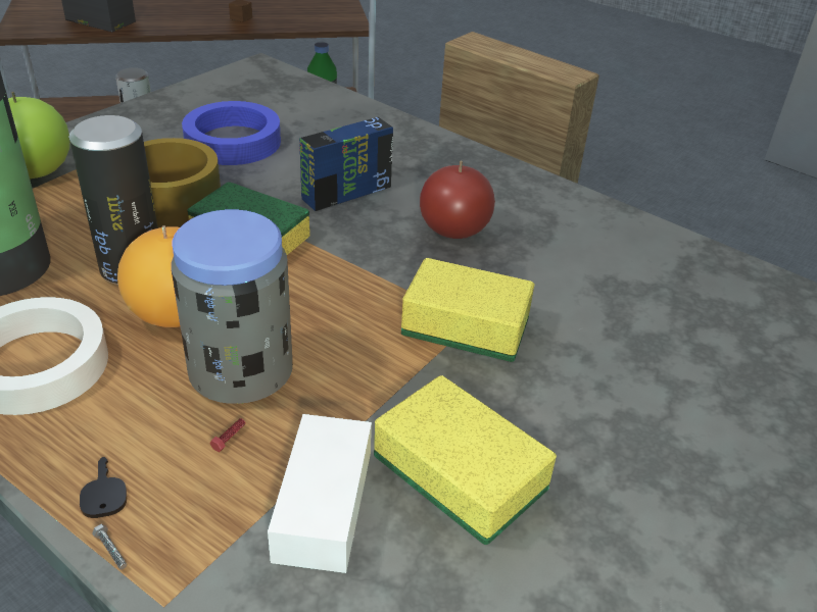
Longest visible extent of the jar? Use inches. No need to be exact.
5 in.

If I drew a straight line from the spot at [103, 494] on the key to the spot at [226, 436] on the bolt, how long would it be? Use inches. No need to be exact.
3 in.

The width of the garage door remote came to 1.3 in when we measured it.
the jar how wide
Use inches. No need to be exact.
3 in.

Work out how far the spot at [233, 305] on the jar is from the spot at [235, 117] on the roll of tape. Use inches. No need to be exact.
18 in.

